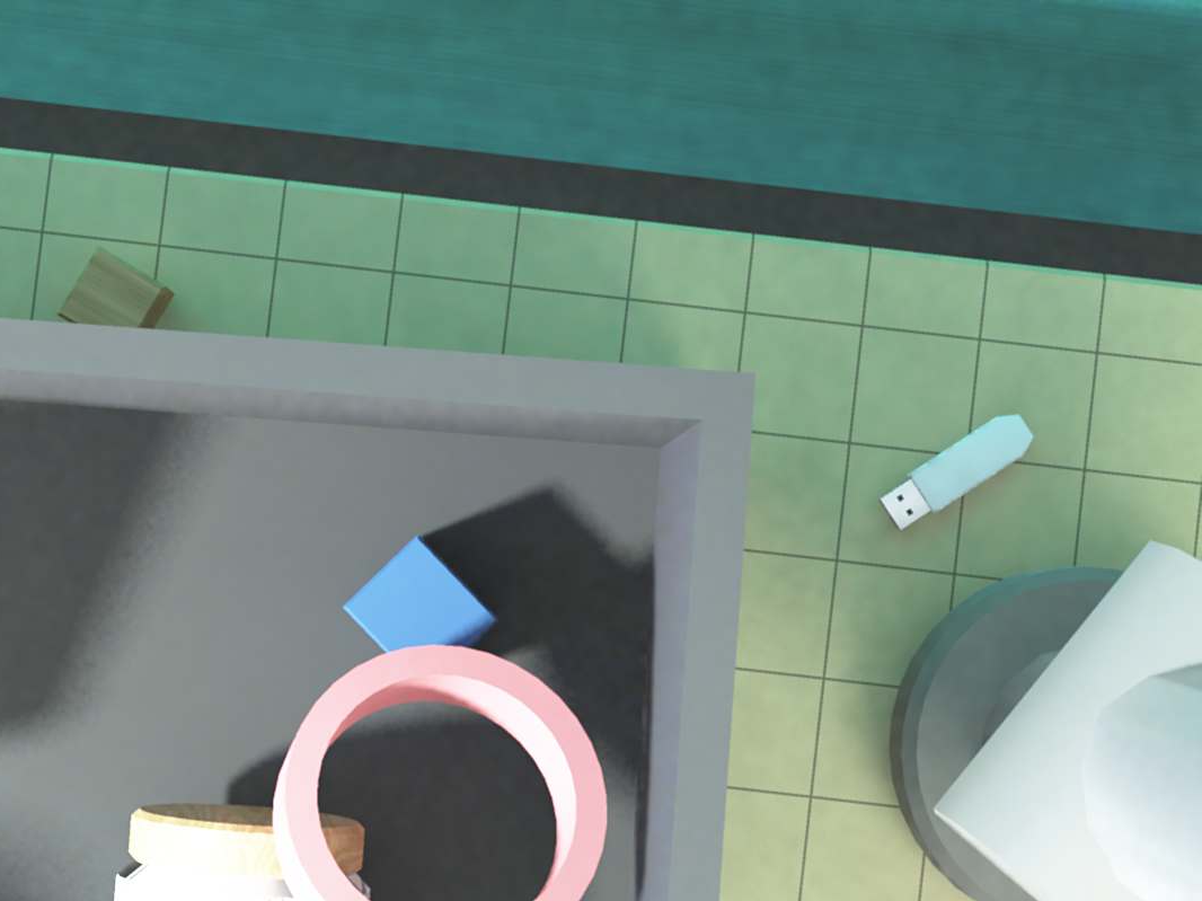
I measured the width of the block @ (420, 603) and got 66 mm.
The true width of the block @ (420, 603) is 66 mm.
